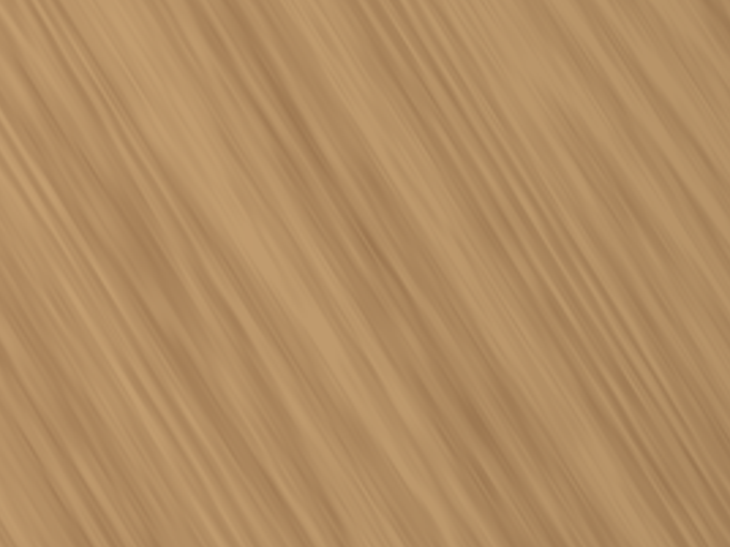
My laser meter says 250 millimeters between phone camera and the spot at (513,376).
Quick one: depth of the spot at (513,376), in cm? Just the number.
25
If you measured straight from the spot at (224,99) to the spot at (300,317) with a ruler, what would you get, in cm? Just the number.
3.9
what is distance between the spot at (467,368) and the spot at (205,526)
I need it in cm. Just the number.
5
